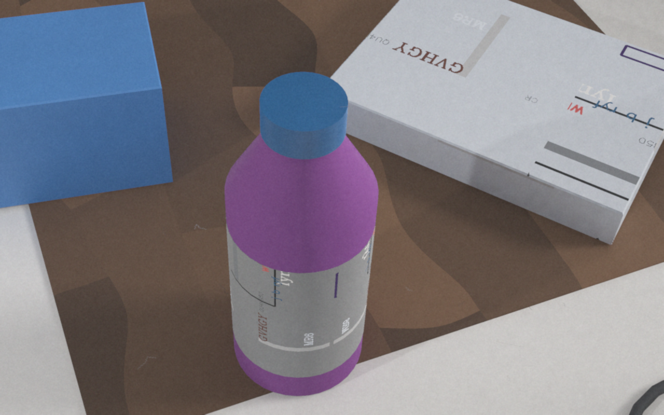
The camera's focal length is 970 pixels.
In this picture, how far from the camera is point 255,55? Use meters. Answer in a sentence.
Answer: It's about 0.567m away.
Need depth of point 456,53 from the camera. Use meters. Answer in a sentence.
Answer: It's about 0.537m away.
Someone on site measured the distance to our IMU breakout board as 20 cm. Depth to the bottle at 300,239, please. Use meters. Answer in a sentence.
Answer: The depth is 0.341m.
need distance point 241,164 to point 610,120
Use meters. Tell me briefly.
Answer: 0.237m
